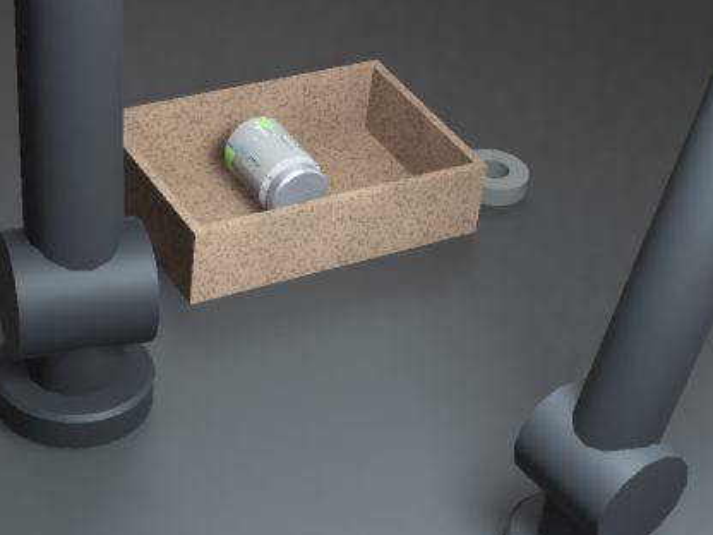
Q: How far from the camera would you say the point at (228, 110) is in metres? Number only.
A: 1.73
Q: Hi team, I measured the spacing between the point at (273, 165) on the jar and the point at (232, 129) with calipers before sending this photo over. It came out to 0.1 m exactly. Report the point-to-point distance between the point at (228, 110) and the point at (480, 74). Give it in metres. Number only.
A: 0.32
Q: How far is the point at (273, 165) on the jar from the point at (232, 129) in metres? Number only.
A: 0.1
